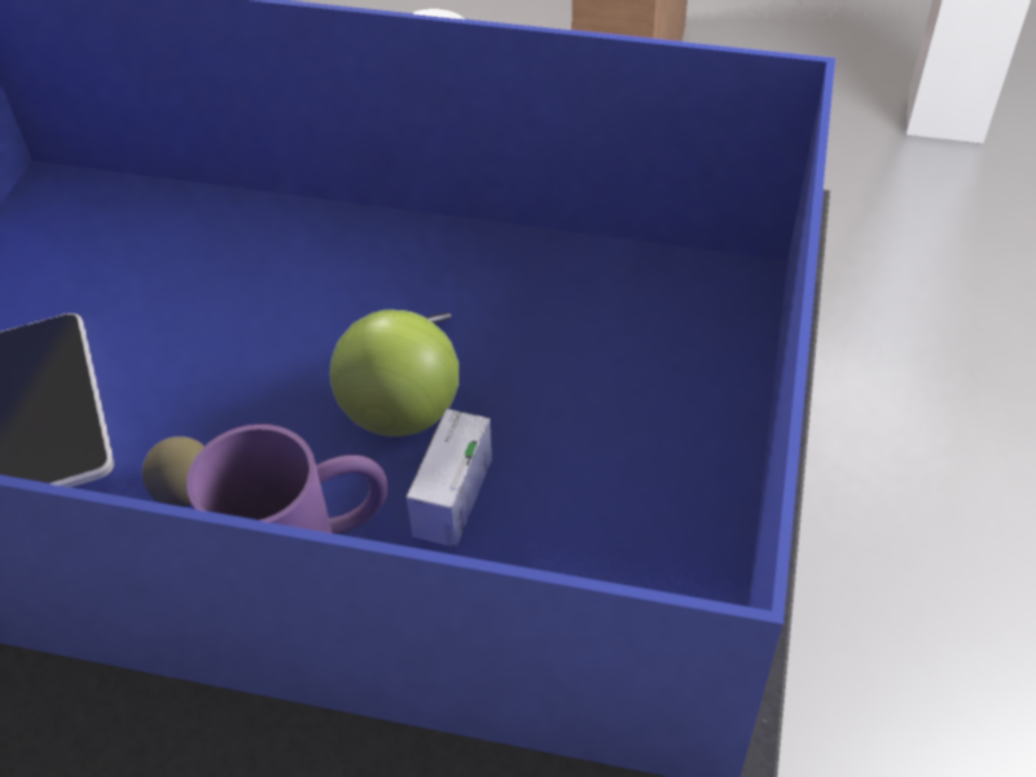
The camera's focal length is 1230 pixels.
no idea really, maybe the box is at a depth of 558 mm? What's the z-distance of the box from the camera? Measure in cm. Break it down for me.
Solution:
Actual size: about 7.9 cm
Endpoints: (424, 539), (474, 416)
Size in the image = sqrt((474 - 424)^2 + (539 - 416)^2) = 133 px
Distance from the camera = focal length * actual size / size in the image = 1230 * 7.9 / 133 = 73.1 cm
